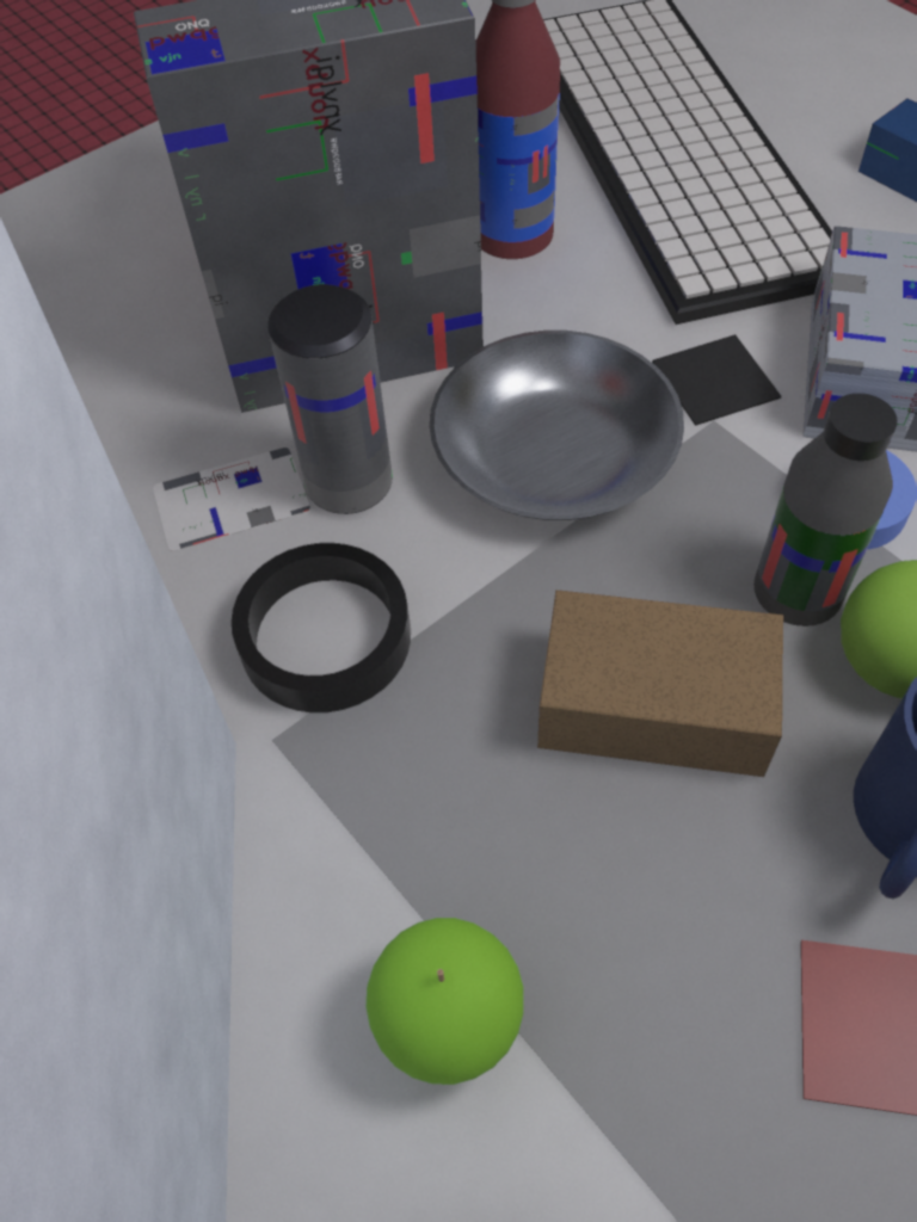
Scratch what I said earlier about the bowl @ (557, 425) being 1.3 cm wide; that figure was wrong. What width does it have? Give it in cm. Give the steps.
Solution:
Distance from the camera ≈ 66.8 cm
Edge pixels: (429, 425), (683, 425)
Size in the image = 683 - 429 = 254 px
Focal length ≈ 1140 px
Physical size = distance from the camera · size in the image / focal length = 66.8 · 254 / 1140 = 14.9 cm
